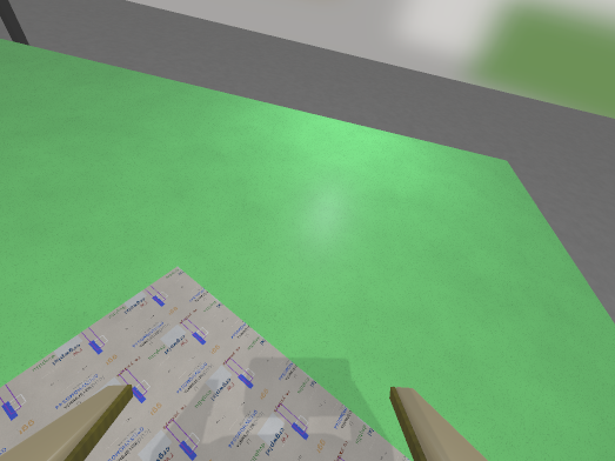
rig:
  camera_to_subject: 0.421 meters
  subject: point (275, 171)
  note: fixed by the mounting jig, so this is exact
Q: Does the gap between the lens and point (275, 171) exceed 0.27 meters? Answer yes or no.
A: Yes
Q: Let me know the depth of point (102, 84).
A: 0.523 meters
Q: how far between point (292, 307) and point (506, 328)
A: 0.228 meters
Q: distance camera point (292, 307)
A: 0.268 meters
